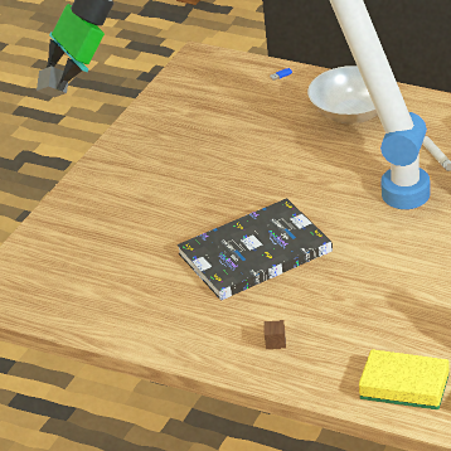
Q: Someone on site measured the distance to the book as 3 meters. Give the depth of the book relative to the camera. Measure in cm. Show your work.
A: Distance from the camera ≈ 300.0 cm (from the question)
No estimate is needed, so the answer is 300.0 cm.
